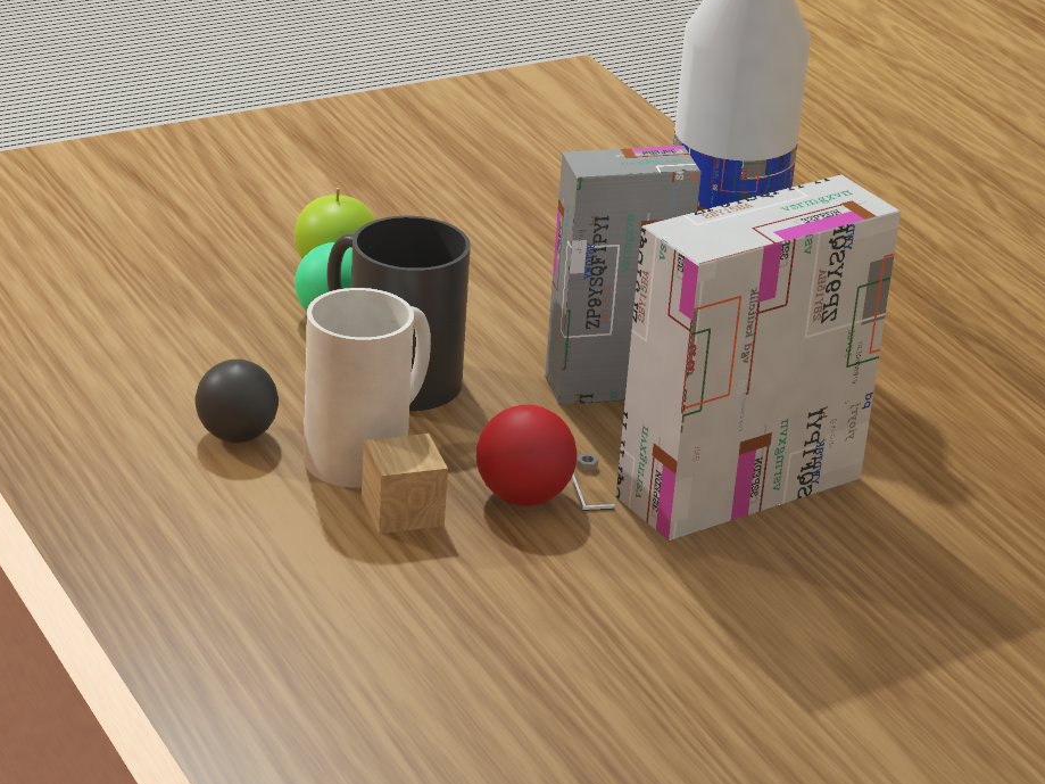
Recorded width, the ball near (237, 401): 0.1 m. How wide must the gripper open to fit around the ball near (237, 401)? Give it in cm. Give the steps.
Physical size: about 10.0 cm, as given
No estimate is needed, so the answer is 10.0 cm.
